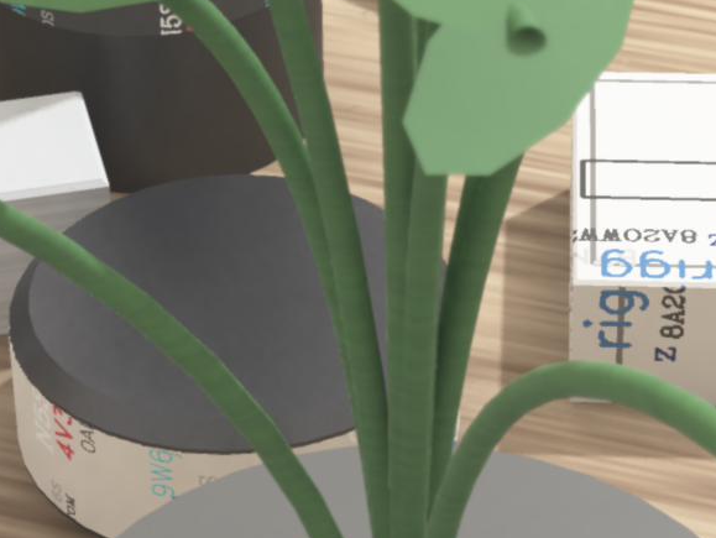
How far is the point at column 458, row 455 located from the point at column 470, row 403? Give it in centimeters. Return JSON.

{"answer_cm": 25.3}

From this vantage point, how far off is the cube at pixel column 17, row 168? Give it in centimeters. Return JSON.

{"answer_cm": 65.7}

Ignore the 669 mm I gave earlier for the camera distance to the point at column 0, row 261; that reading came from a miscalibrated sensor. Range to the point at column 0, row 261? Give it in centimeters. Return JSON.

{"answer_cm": 65.8}

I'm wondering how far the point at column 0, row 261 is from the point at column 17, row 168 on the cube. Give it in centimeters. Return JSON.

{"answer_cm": 1.9}

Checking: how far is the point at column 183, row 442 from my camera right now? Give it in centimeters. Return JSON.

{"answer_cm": 59.2}

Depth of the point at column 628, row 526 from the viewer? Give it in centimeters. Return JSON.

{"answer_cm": 47.8}

